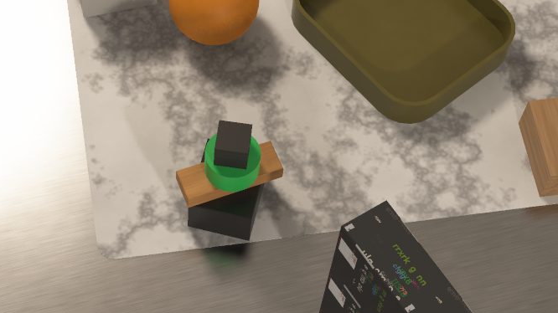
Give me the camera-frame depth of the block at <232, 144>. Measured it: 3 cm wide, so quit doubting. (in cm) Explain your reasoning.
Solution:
Physical span = 3.0 cm (from the question)
Edges: (215, 142), (249, 146)
Span in the image = sqrt((249 - 215)^2 + (146 - 142)^2) = 34 px
Focal length: about 1330 px
Depth = focal length * physical span / span in the image = 1330 * 3.0 / 34 = 117.4 cm
